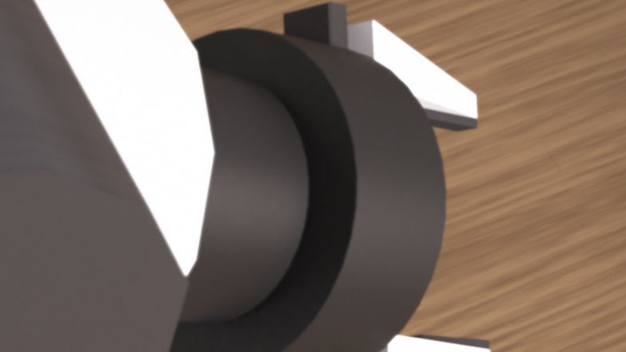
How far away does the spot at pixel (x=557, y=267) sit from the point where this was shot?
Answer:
192.1 centimetres
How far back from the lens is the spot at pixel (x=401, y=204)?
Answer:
44.2 centimetres
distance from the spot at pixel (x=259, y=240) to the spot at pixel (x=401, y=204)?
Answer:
3.2 centimetres
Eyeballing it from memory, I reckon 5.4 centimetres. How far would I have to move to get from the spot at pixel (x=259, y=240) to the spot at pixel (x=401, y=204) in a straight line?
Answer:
3.2 centimetres
